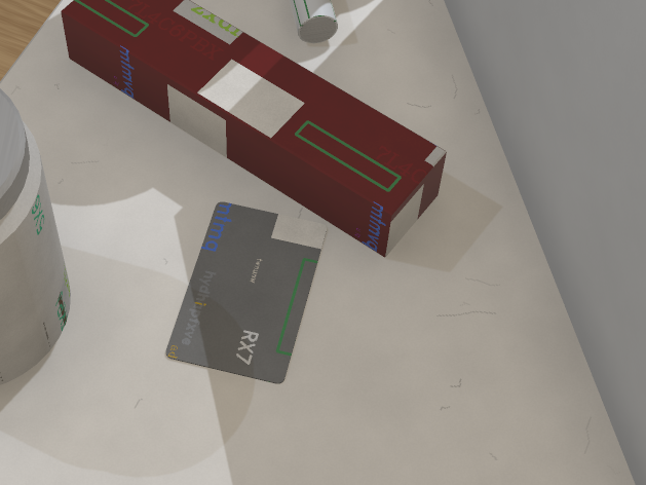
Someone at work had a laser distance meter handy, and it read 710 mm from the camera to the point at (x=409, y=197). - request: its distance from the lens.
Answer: 710 mm
